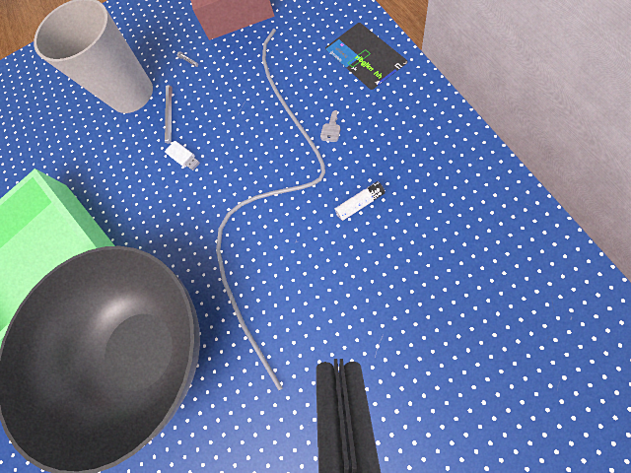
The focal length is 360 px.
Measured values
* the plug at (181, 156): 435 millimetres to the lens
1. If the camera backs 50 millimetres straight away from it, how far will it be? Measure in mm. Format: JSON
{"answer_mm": 485}
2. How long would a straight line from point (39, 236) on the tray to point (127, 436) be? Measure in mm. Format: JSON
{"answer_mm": 269}
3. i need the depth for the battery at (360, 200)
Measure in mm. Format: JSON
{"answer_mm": 371}
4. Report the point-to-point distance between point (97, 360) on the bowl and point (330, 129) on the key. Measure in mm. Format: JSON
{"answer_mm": 352}
